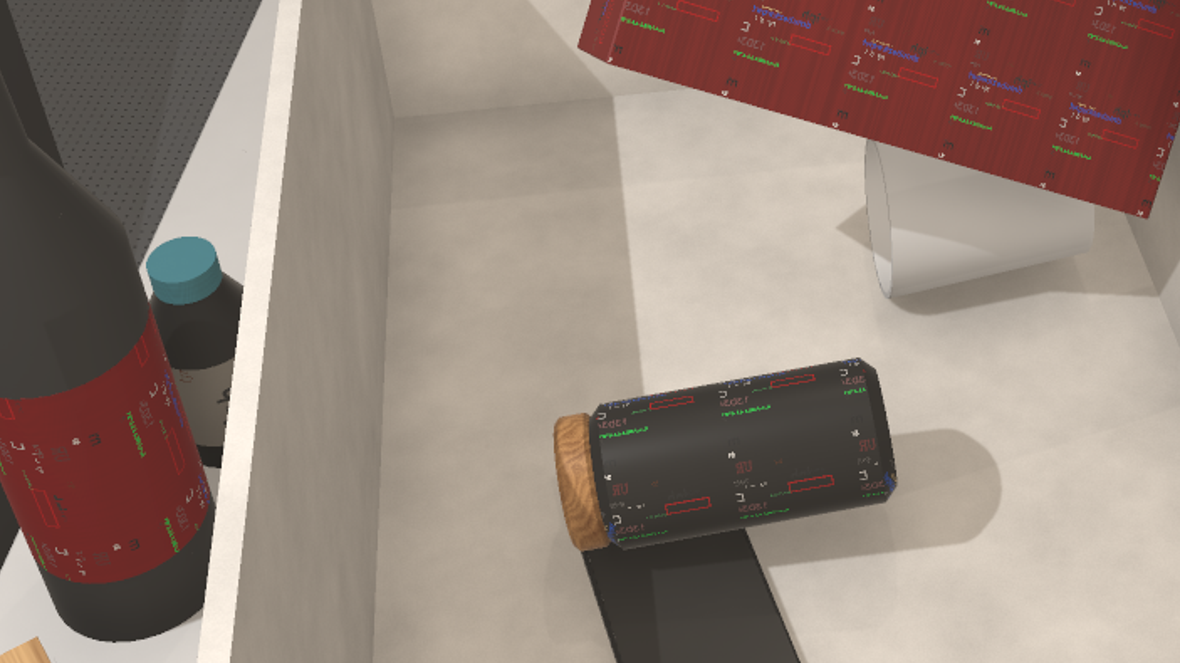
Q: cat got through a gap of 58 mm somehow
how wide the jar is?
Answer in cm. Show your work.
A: Depth ≈ 79.8 cm
Edges: (710, 385), (736, 529)
Apparent size = sqrt((736 - 710)^2 + (529 - 385)^2) = 146 px
Focal length ≈ 1910 px
Actual size = depth * apparent size / focal length = 79.8 * 146 / 1910 = 6.1 cm
